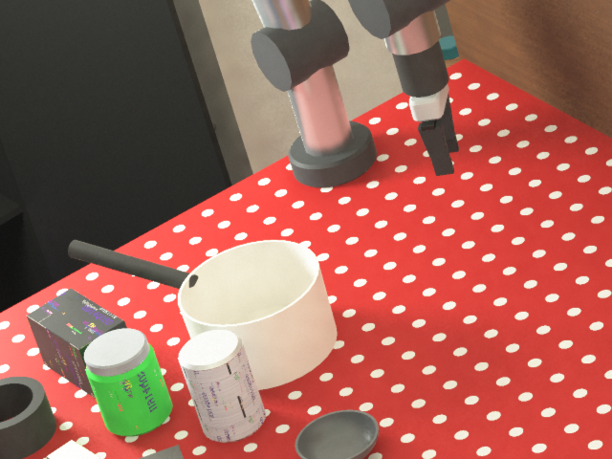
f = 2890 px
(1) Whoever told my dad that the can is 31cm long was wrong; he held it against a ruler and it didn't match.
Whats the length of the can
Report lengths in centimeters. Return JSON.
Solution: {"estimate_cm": 13}
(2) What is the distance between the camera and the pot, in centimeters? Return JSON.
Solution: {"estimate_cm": 346}
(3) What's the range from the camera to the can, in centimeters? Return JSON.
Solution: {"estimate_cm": 322}
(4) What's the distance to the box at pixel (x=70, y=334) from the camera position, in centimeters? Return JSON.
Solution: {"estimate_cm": 340}
